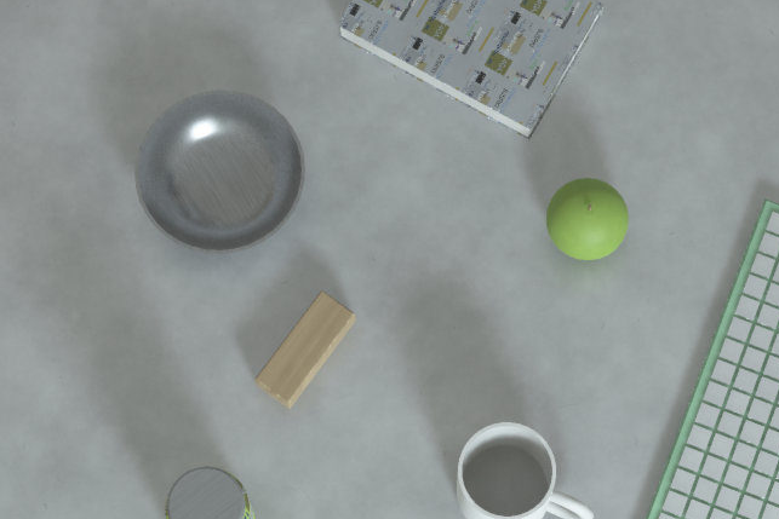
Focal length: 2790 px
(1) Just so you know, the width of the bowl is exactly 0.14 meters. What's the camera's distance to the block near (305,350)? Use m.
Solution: 2.29 meters
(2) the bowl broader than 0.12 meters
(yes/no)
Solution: yes
